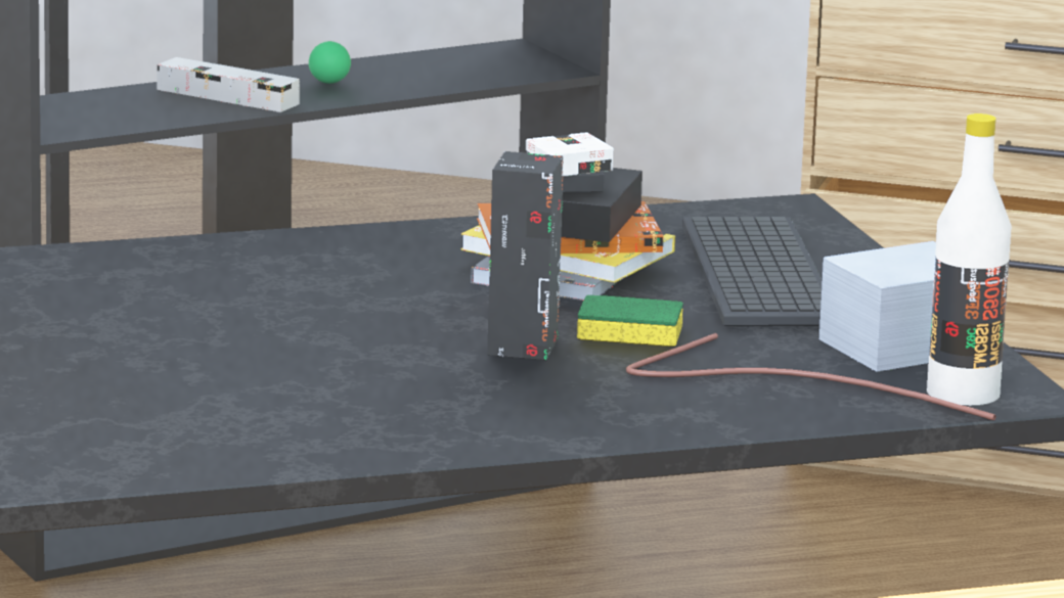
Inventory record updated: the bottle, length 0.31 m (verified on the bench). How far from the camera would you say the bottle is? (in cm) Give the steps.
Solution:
Physical size ≈ 31.0 cm (your figure)
Edge pixels: (962, 404), (981, 113)
Apparent size = √((981 - 962)² + (404 - 113)²) = 292 px
Focal length ≈ 3860 px
Depth = focal length · physical size / apparent size = 3860 · 31.0 / 292 = 409.8 cm
